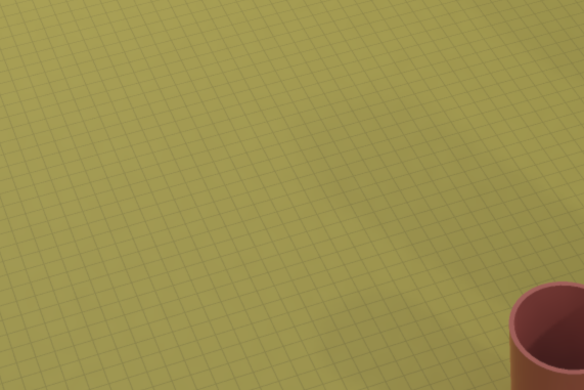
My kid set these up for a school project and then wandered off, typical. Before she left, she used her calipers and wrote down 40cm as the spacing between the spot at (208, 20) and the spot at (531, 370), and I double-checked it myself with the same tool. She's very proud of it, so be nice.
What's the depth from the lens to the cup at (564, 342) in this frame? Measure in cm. The camera is 81.7cm from the cup at (564, 342).
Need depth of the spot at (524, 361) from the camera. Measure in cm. Depth: 76.6cm.
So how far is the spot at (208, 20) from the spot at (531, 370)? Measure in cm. It comes to 40cm.
